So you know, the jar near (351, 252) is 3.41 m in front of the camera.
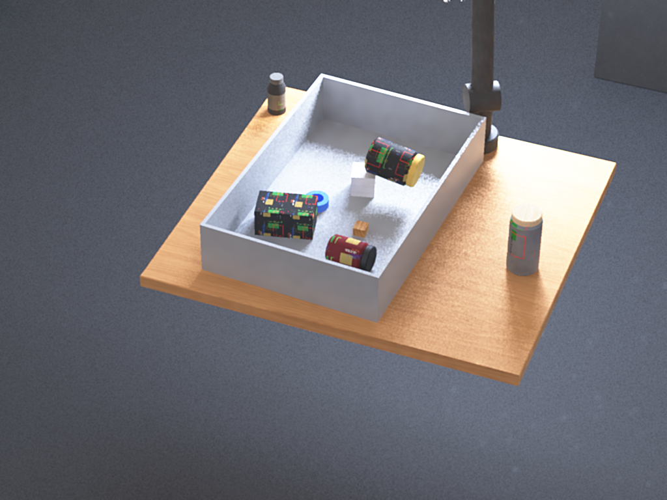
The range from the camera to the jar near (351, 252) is 3.41 m.
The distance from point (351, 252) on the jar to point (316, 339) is 0.84 m.
